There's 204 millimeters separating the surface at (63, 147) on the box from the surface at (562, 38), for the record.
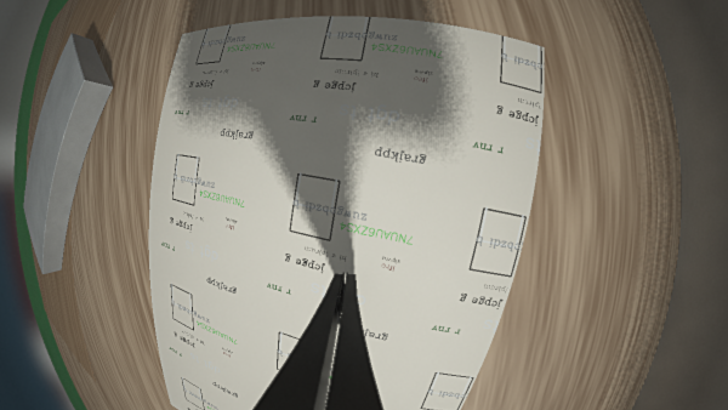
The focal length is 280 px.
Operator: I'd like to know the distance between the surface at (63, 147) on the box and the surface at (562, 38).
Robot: That's given as 204 millimeters.
